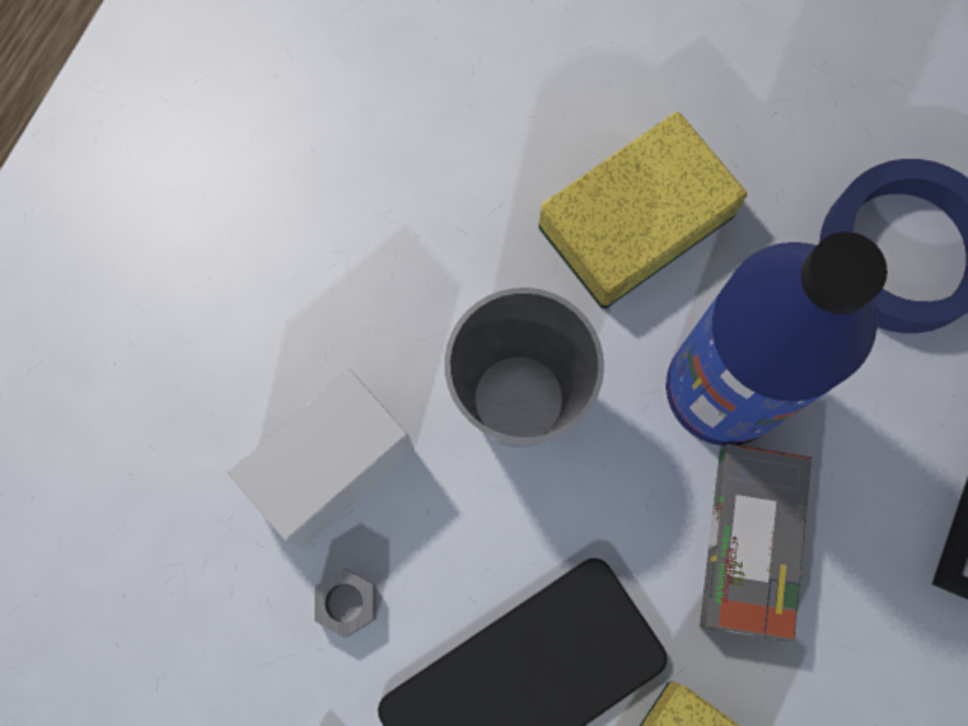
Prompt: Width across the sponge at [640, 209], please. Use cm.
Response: 7.1

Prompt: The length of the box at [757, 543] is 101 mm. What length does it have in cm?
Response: 10.1

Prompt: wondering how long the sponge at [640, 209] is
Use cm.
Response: 10.6

